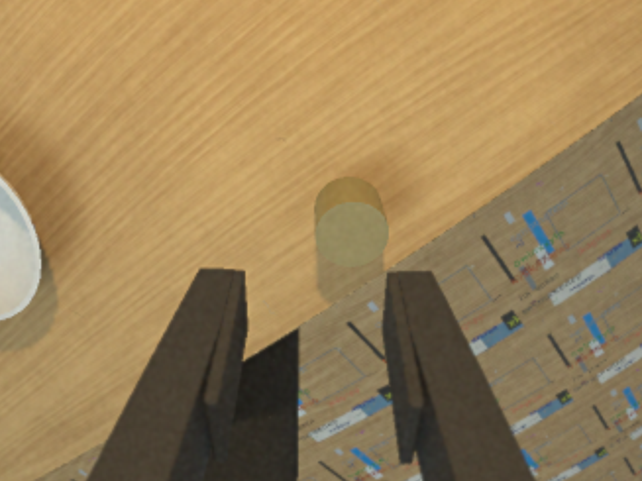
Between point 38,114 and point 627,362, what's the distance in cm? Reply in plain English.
166.7cm or so.
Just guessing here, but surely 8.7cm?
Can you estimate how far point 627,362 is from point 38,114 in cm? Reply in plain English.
I'd say 166.7cm.
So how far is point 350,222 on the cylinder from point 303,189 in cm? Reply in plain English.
About 3.3cm.
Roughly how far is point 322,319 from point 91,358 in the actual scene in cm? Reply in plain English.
About 106.7cm, straight-line.
